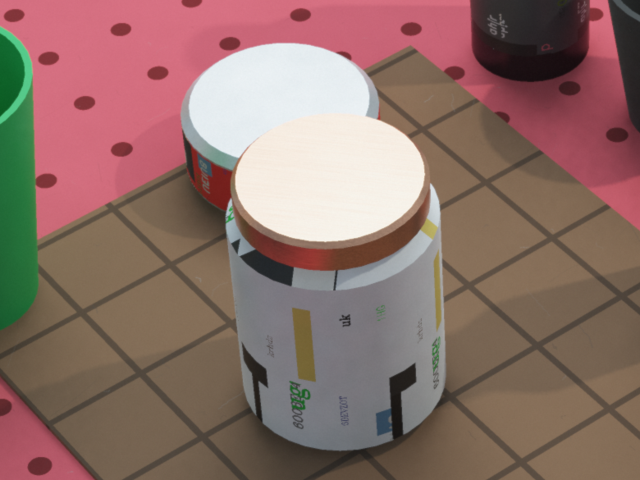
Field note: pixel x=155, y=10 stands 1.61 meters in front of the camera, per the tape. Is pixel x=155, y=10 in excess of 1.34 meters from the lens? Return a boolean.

True

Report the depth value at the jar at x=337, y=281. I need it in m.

1.27 meters from the camera.

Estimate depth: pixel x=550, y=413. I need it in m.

The depth is 1.36 meters.

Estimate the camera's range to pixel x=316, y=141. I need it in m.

The depth is 1.3 meters.

